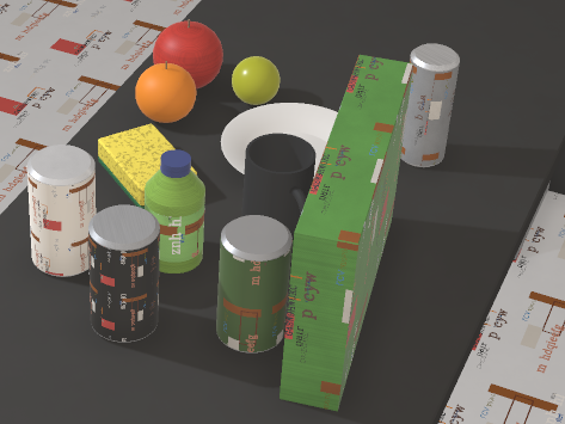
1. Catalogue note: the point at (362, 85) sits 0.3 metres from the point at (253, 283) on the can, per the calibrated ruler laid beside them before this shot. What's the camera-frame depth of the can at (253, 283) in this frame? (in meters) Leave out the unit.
1.77
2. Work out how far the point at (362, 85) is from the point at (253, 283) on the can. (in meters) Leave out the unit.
0.3
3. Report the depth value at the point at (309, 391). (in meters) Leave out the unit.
1.77
